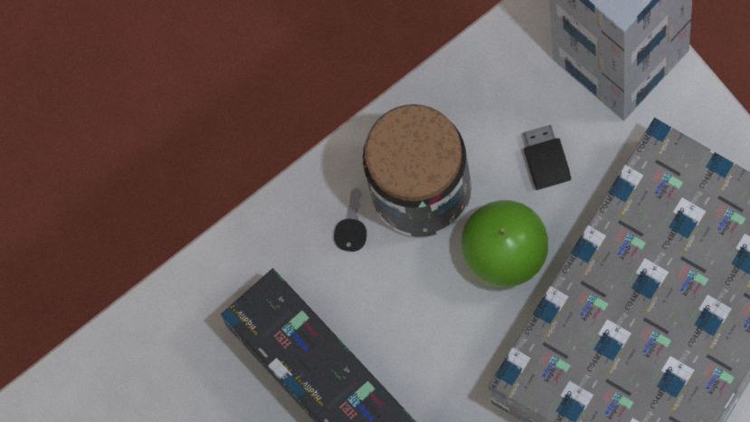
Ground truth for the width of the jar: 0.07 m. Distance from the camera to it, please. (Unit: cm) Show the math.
True size ≈ 7.0 cm (your figure)
Edge pixels: (367, 183), (466, 158)
Size in pixels = √((466 - 367)² + (183 - 158)²) = 102 px
Focal length ≈ 3520 px
Depth = focal length · true size / size in pixels = 3520 · 7.0 / 102 = 241.6 cm
